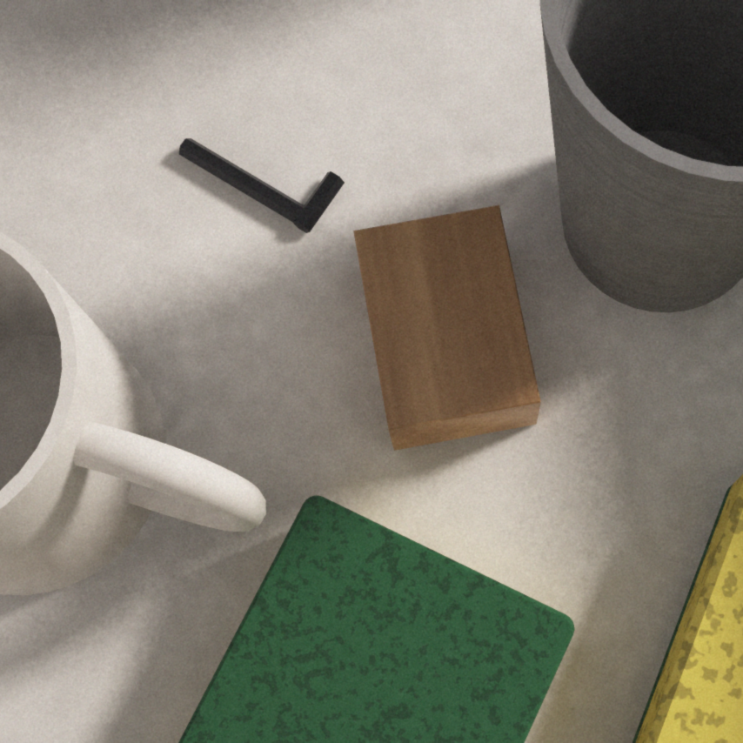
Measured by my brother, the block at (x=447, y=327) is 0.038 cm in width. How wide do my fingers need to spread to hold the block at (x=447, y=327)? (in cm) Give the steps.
0.038 cm can't be right, so I'll go by the picture.
Depth ≈ 32.9 cm
Edge pixels: (373, 340), (522, 313)
Size in the image = √((522 - 373)² + (340 - 313)²) = 151 px
Focal length ≈ 1310 px
Real size = depth · size in the image / focal length = 32.9 · 151 / 1310 = 3.8 cm
